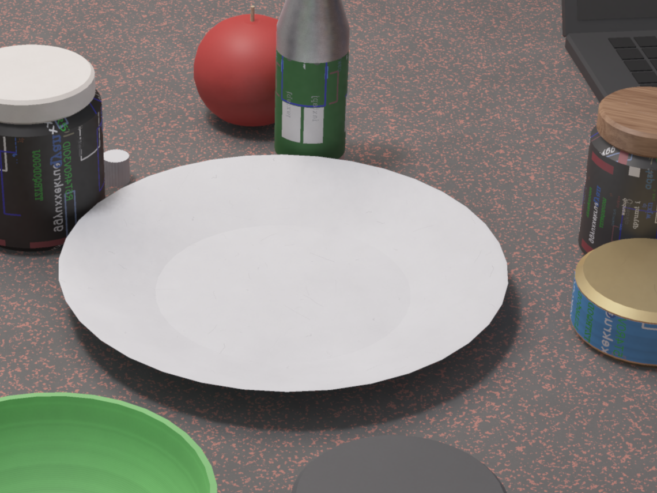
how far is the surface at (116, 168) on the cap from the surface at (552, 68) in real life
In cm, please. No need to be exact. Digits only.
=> 34
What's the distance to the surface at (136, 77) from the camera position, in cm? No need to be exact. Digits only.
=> 127
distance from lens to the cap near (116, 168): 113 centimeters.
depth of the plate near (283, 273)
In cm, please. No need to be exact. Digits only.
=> 105
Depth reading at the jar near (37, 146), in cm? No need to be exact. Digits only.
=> 103
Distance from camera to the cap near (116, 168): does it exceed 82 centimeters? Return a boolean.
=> True
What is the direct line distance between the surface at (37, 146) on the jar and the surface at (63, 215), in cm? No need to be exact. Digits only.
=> 5
